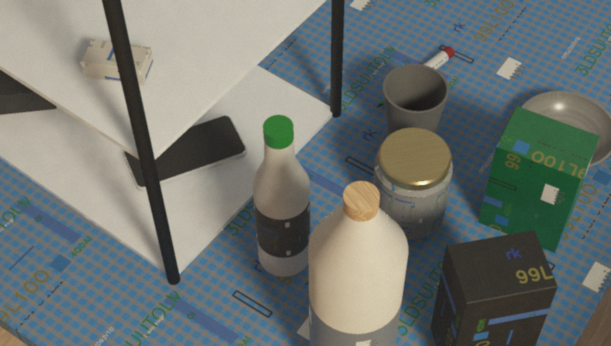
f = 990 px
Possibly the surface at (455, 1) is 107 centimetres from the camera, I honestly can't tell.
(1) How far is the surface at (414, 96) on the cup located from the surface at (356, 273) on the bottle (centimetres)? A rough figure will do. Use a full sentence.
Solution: From the surface at (414, 96) on the cup to the surface at (356, 273) on the bottle it is 44 centimetres.
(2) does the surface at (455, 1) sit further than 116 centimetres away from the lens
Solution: Yes.
